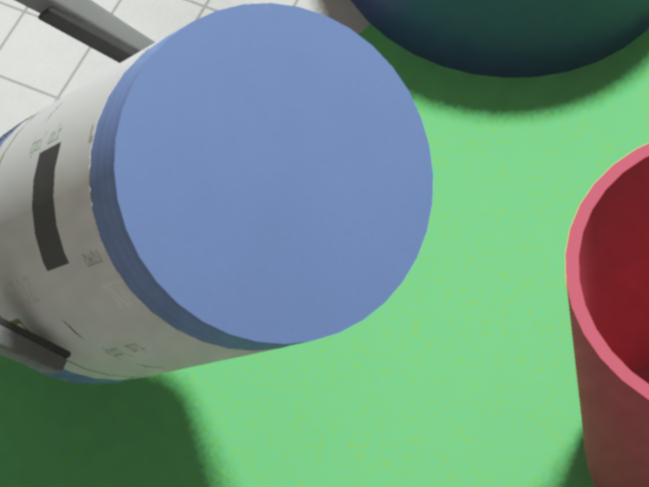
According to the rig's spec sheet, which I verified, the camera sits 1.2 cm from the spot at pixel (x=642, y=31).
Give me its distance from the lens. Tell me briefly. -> 1.2 cm can't be right. It looks like about 67.9 cm.
